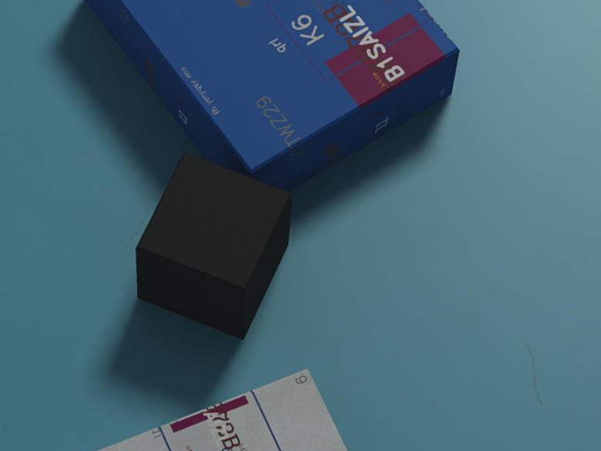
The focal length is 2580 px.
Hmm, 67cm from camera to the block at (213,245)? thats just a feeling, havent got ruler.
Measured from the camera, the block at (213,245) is 73.3cm away.
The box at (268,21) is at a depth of 77.5cm.
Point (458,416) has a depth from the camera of 75cm.
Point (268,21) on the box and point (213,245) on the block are 8cm apart.
